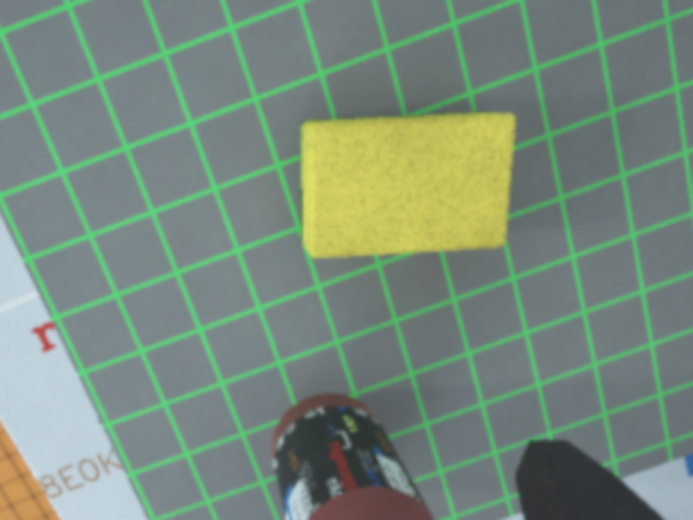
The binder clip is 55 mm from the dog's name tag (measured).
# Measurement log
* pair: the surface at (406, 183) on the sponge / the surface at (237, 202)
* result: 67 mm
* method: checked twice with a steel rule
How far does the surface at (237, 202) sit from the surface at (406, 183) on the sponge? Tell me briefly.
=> Using the given value, 67 mm.
